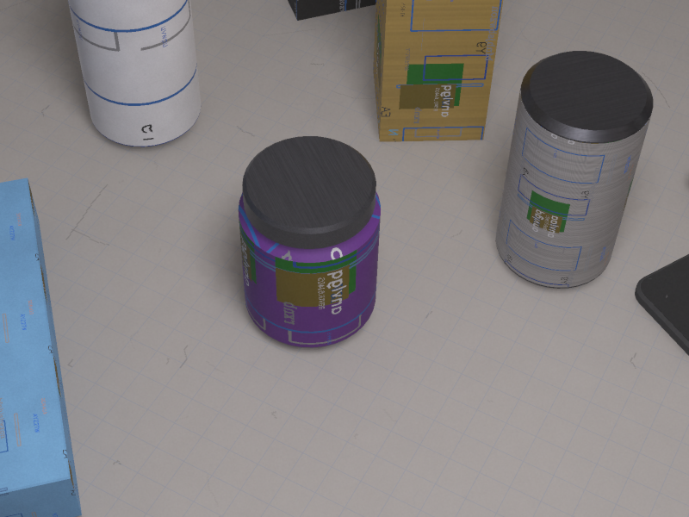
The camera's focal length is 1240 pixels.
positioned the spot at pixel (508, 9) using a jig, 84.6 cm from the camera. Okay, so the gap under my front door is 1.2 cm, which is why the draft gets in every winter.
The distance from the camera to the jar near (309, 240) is 59.3 cm.
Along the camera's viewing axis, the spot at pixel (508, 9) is 84.6 cm out.
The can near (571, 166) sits 61.3 cm from the camera.
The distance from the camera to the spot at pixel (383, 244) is 71 cm.
